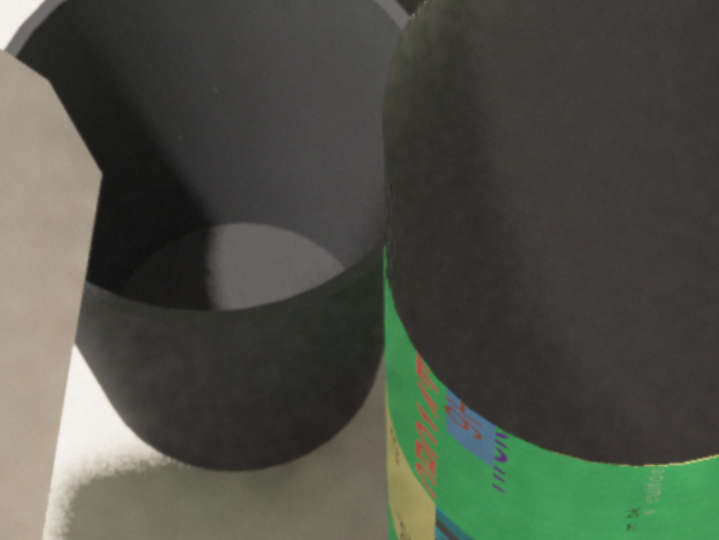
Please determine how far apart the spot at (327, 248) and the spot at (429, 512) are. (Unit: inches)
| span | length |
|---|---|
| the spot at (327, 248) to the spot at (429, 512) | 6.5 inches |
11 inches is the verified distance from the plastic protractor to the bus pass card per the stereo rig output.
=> 6.5 inches.
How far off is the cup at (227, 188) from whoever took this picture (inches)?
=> About 25 inches.
